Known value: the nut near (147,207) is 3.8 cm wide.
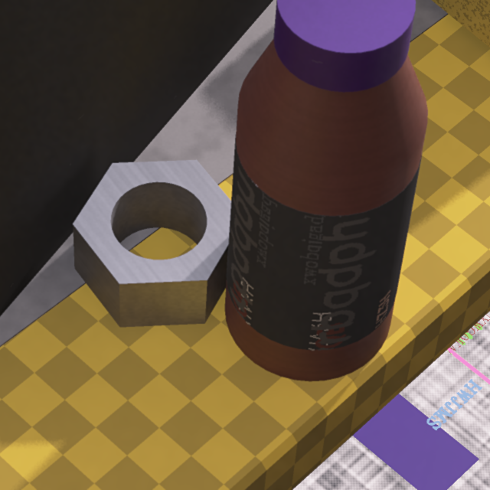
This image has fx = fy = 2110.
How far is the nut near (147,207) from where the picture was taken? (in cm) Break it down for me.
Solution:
Actual size = 3.8 cm, as given
Edges: (73, 246), (228, 240)
Apparent size = √((228 − 73)² + (246 − 240)²) = 155 px
Distance from the camera = focal length × actual size / apparent size = 2110 × 3.8 / 155 = 51.7 cm
